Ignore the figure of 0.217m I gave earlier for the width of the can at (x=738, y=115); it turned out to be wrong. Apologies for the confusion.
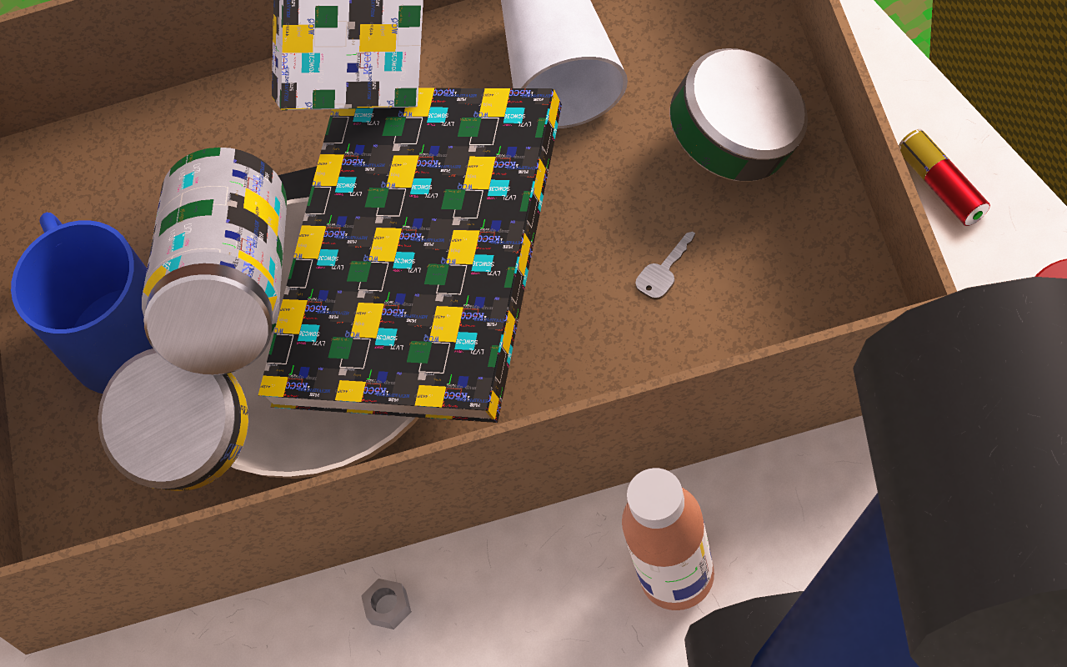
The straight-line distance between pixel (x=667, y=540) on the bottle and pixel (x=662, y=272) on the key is 0.243m.
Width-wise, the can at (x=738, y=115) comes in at 0.083m.
